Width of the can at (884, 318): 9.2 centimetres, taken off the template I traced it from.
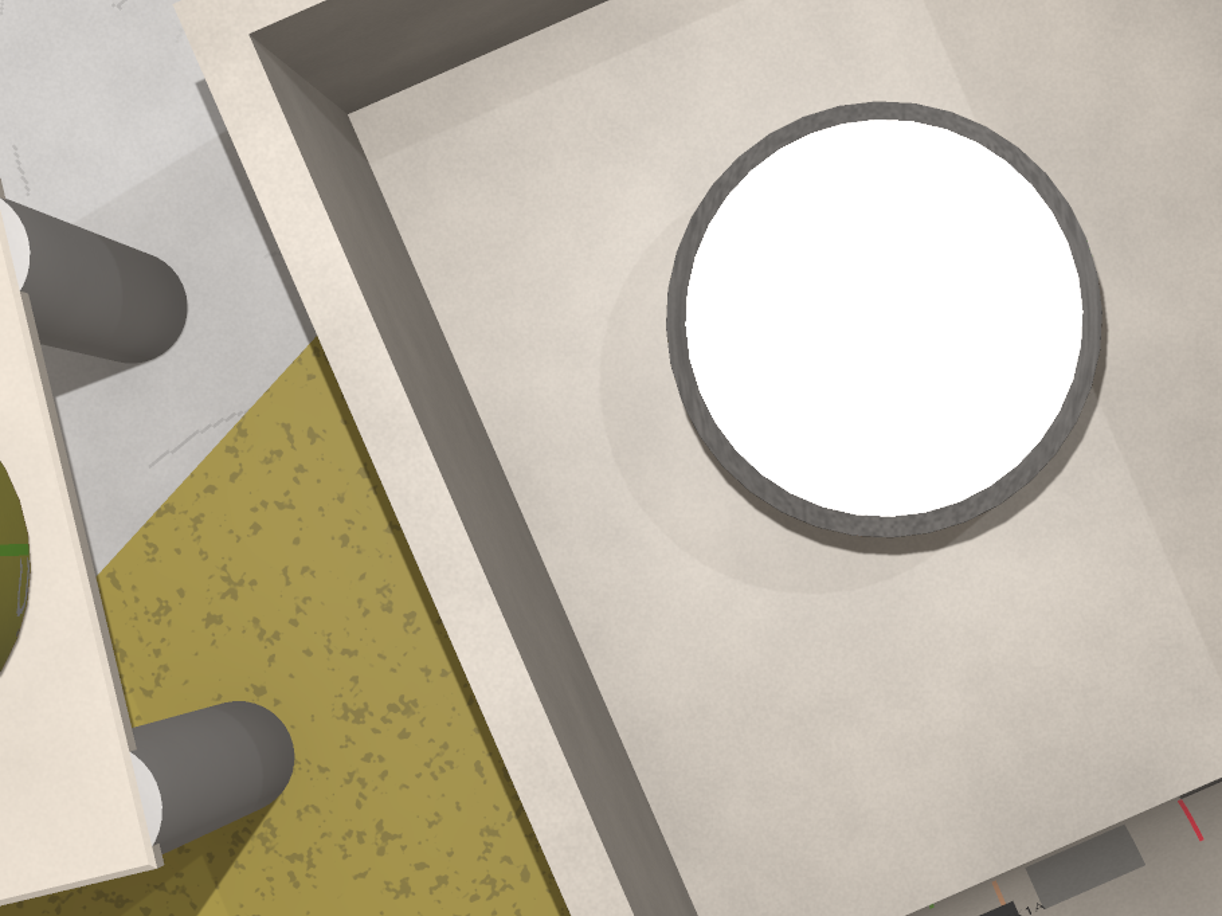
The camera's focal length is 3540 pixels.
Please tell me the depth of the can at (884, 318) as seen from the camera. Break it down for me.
Actual size ~ 9.2 cm, as given
Endpoints: (690, 416), (1077, 223)
Size in the image = sqrt((1077 - 690)**2 + (416 - 223)**2) = 432 px
Distance = focal length * actual size / size in the image = 3540 * 9.2 / 432 = 75.4 cm
